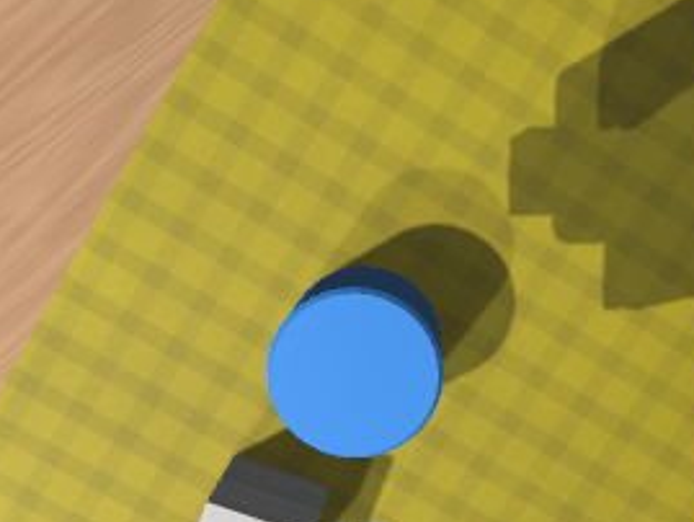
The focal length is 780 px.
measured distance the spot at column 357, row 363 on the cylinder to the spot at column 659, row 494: 8.2 cm.
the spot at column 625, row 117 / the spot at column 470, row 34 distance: 3.8 cm.
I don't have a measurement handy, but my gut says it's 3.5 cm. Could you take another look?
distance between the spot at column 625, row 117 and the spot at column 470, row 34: 3.8 cm.
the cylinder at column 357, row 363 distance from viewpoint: 15 cm.
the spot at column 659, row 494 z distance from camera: 17.3 cm.
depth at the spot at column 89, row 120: 17.3 cm.
